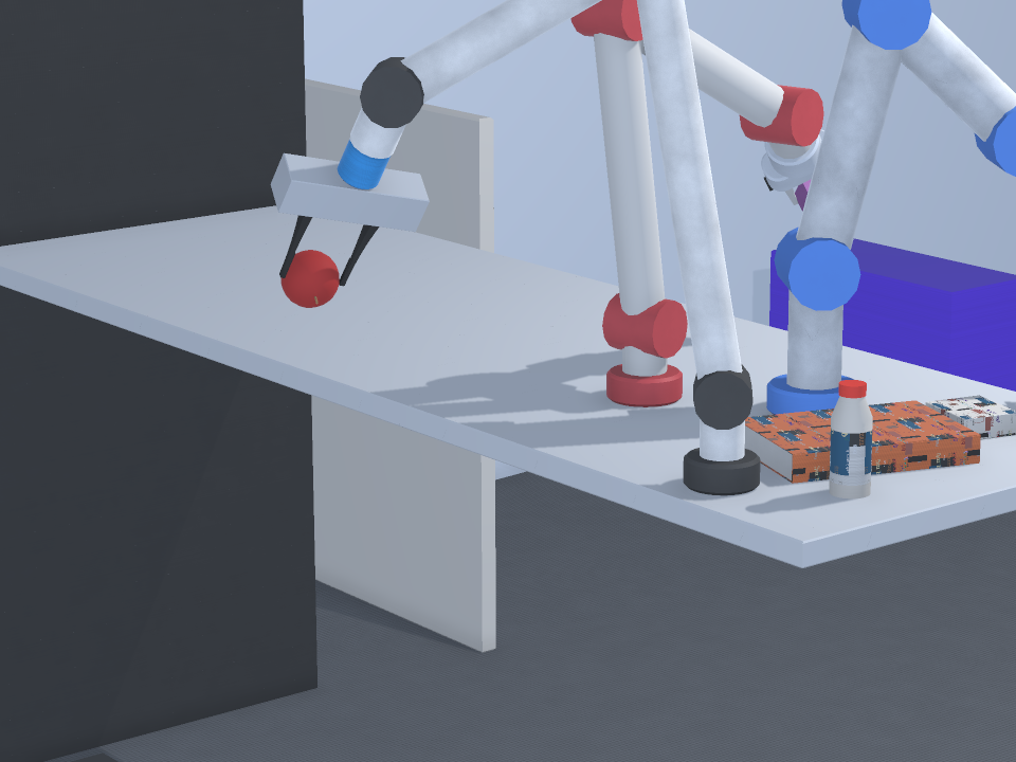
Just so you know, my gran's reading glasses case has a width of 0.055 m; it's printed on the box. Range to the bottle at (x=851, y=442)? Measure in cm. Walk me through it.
Real size ≈ 4.3 cm
Opposite edges: (831, 438), (871, 439)
Apparent size = √((871 − 831)² + (439 − 438)²) = 40 px
Focal length ≈ 2910 px
Distance = focal length × real size ÷ apparent size = 2910 × 4.3 ÷ 40 = 312.8 cm
